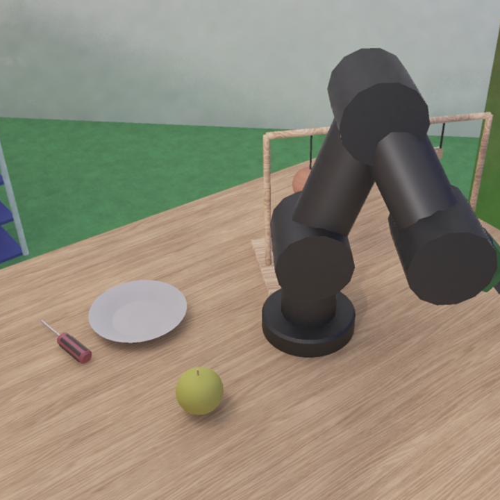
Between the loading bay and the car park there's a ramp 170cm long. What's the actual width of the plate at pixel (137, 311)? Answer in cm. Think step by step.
Depth ≈ 106.1 cm
Opposite edges: (89, 319), (186, 303)
Size in pixels = √((186 - 89)² + (319 - 303)²) = 98 px
Focal length ≈ 690 px
Physical size = depth × size in pixels / focal length = 106.1 × 98 / 690 = 15.1 cm
